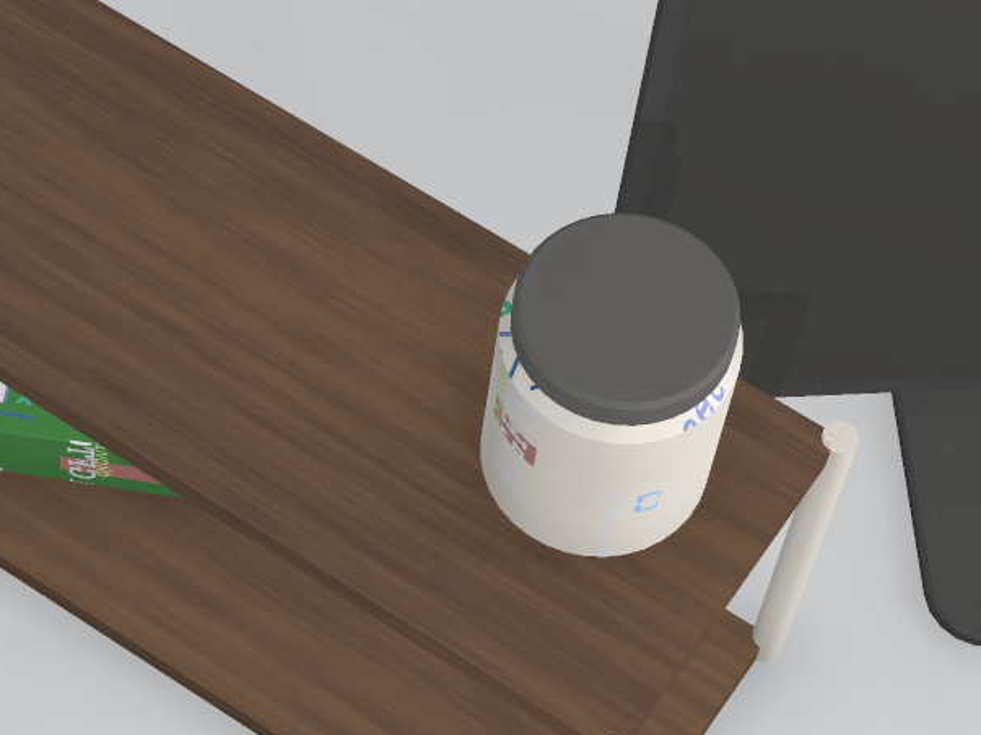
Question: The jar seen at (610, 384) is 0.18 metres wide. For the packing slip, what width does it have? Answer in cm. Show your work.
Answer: True span = 18.0 cm (from the question)
So the width is 18.0 cm.
